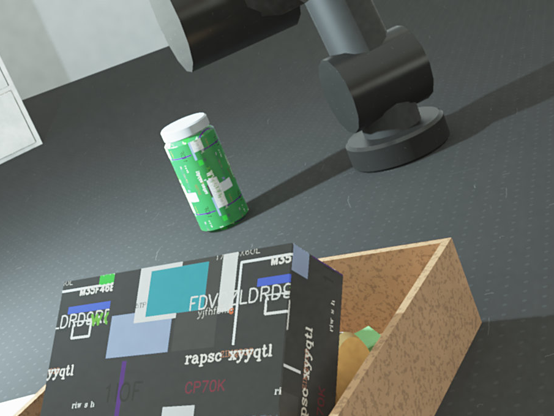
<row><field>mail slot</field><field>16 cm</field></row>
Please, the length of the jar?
15 cm.

